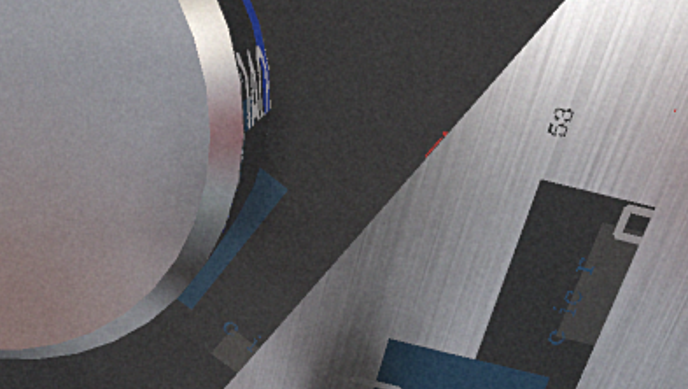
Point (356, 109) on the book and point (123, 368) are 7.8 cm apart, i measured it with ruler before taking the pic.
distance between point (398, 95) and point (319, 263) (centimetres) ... 3.7
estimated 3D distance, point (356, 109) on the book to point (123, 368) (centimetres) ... 7.8
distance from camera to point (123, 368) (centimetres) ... 14.6
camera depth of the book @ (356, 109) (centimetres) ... 12.9
